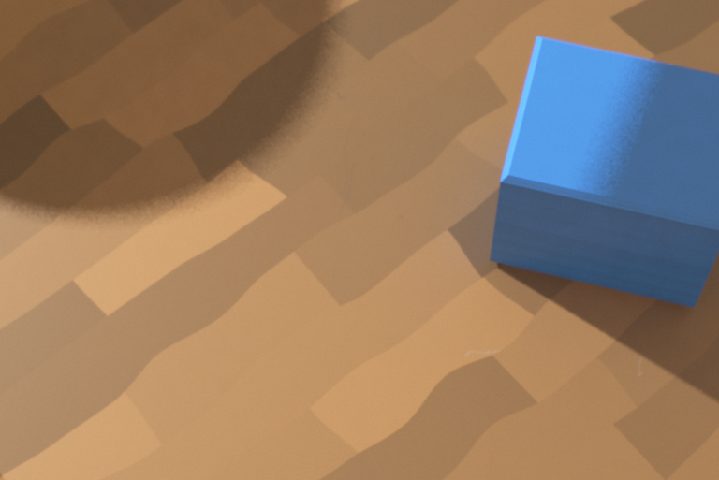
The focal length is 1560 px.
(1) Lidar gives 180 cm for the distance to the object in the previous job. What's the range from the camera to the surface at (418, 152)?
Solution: 34.2 cm.
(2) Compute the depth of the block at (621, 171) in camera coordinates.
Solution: 29.7 cm.
